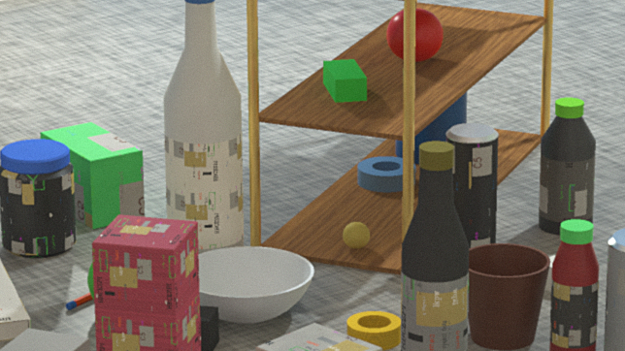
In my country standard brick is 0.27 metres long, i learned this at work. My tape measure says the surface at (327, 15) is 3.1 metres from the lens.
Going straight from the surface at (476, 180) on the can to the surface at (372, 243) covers 0.13 metres.
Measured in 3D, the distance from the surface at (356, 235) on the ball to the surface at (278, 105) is 0.14 metres.
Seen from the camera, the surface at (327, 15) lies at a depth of 3.1 metres.
